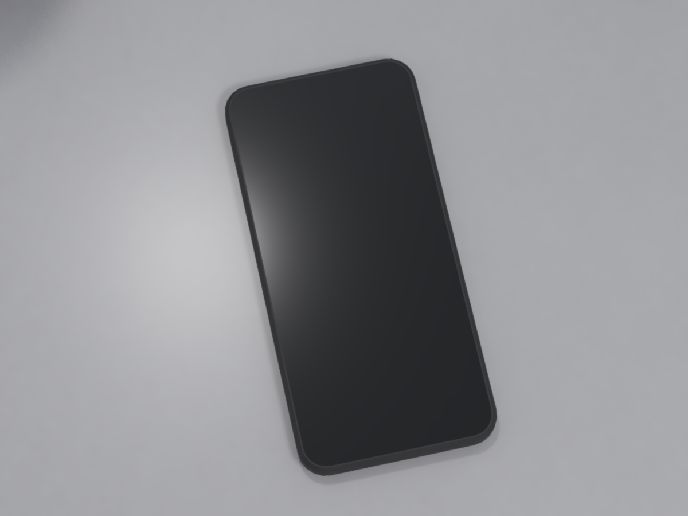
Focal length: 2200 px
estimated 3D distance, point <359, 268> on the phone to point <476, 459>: 79 mm
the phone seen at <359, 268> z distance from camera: 776 mm
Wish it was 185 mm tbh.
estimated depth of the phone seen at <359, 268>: 776 mm
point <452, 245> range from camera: 779 mm
